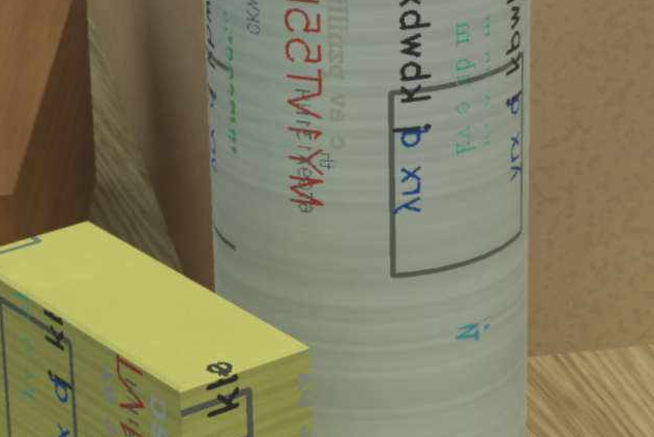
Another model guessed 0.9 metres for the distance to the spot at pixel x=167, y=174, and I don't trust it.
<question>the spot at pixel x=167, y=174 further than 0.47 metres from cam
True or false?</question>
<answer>True</answer>
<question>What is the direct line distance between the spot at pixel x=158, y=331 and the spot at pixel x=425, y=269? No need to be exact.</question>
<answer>0.08 metres</answer>
